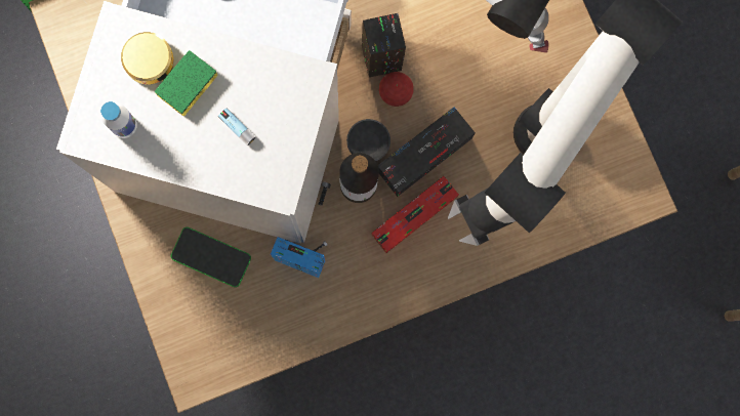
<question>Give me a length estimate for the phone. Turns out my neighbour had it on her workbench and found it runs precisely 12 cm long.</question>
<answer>12 cm</answer>
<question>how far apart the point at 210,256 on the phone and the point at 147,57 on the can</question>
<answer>49 cm</answer>
